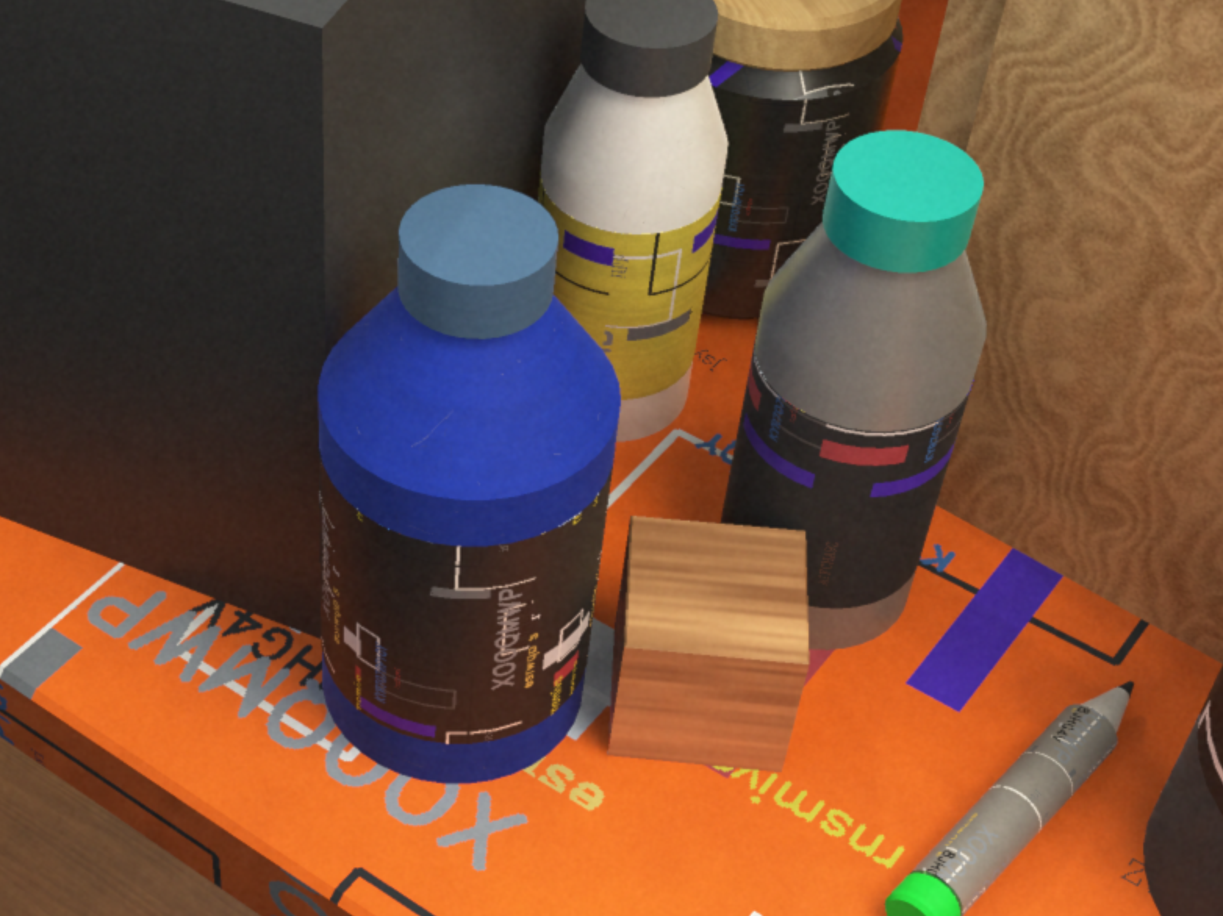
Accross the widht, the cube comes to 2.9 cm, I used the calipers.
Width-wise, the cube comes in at 2.9 cm.
